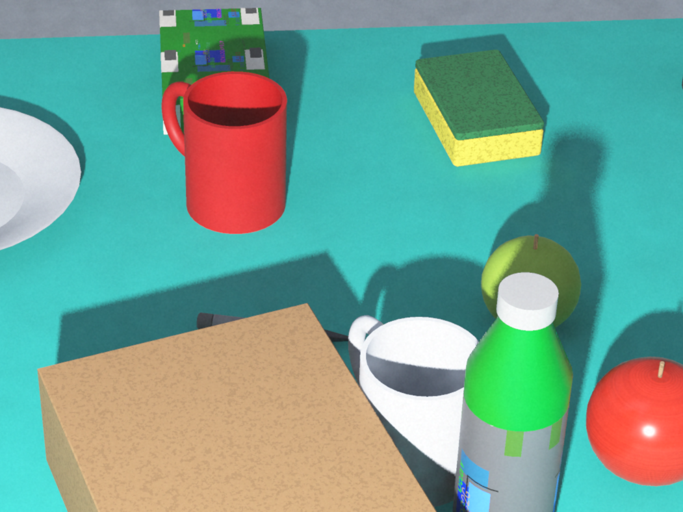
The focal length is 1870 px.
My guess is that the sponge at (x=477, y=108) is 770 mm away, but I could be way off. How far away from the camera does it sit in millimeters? 1328 mm
